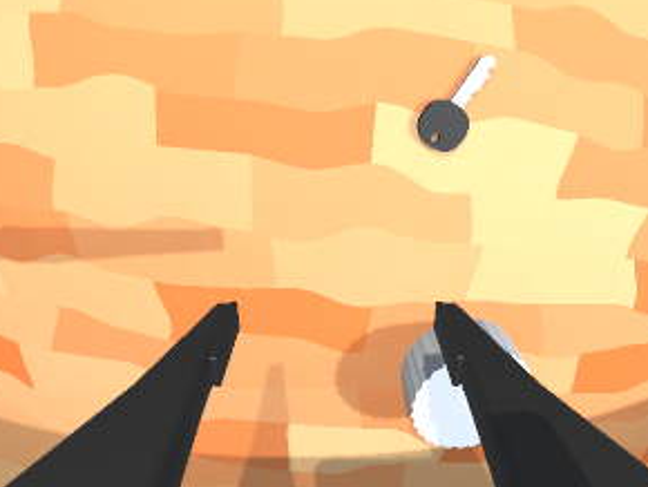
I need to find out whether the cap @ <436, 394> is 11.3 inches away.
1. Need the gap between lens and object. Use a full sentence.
Measured from the camera, the cap @ <436, 394> is 8.1 inches away.
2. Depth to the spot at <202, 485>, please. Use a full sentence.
The camera is separated from the spot at <202, 485> by 10.6 inches.
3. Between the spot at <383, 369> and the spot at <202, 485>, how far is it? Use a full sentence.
From the spot at <202, 485> to the spot at <383, 369> it is 5.7 inches.
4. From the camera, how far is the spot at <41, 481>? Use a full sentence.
Measured from the camera, the spot at <41, 481> is 2.7 inches away.
